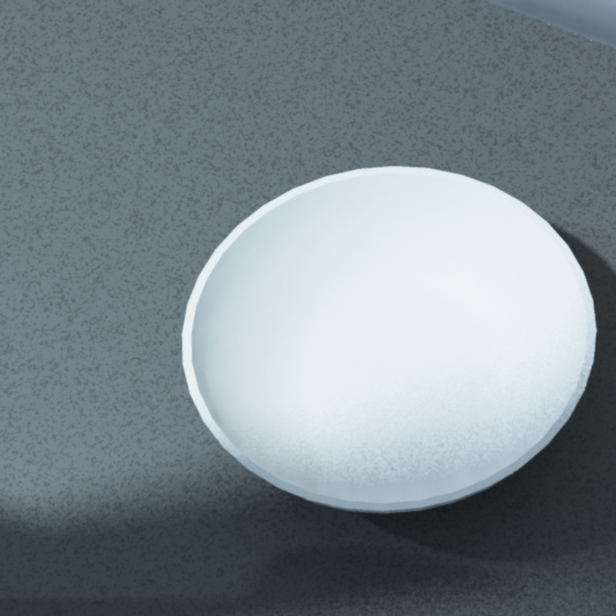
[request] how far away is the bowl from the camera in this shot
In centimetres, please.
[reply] 105.4
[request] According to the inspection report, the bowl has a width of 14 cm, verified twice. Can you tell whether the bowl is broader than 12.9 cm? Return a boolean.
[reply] true
